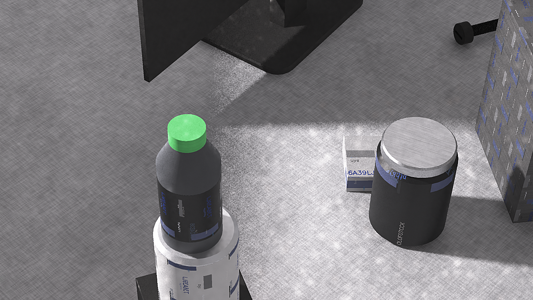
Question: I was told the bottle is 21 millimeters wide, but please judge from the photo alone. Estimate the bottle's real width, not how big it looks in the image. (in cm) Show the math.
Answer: Depth ≈ 85.2 cm
Opposite edges: (157, 185), (221, 183)
Size in the image = √((221 - 157)² + (185 - 183)²) = 64 px
Focal length ≈ 1060 px
Actual size = depth · size in the image / focal length = 85.2 · 64 / 1060 = 5.1 cm
